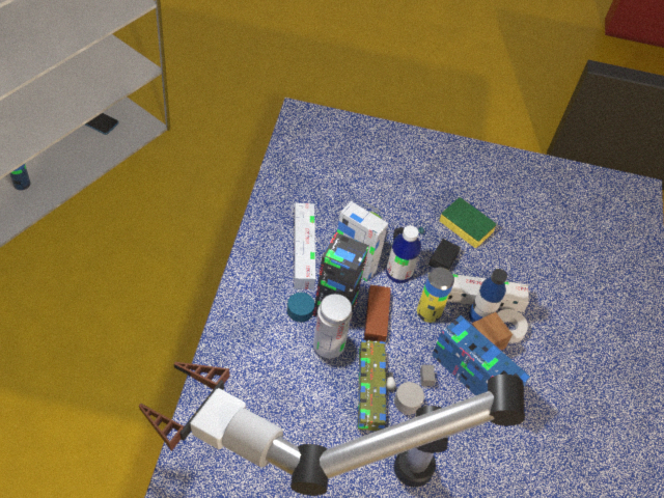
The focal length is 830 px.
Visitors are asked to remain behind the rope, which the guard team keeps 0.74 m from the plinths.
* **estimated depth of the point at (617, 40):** 3.41 m
